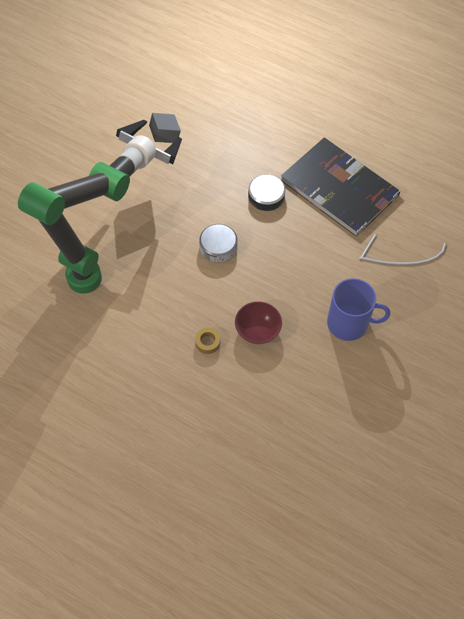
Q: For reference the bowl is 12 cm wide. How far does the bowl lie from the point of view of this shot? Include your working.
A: Physical size ≈ 12.0 cm (your figure)
Opposite edges: (235, 322), (281, 322)
Size in the image = 281 - 235 = 46 px
Focal length ≈ 850 px
Depth = focal length * physical size / size in the image = 850 * 12.0 / 46 = 221.7 cm
